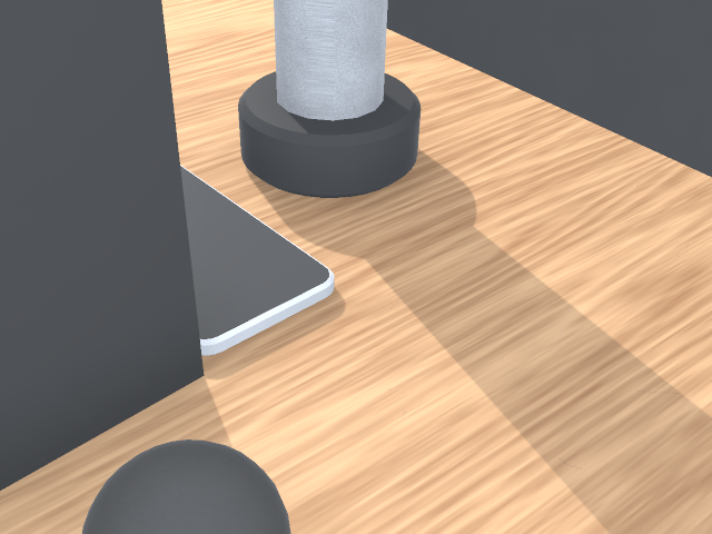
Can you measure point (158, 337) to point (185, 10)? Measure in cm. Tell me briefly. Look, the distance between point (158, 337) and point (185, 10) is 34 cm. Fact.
Measured point to point, point (158, 337) and point (185, 10) are 34 cm apart.
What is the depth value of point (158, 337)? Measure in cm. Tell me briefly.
The camera sees point (158, 337) at a depth of 24 cm.
